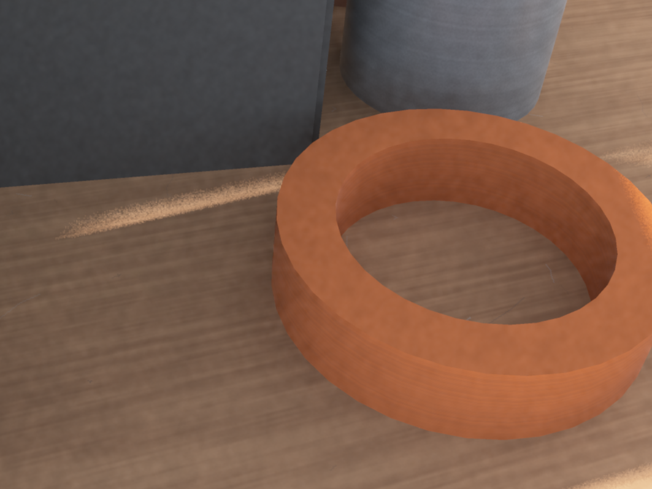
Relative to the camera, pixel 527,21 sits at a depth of 12 inches.
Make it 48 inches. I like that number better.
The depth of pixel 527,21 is 12 inches.
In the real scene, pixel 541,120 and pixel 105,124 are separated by 6.1 inches, point to point.
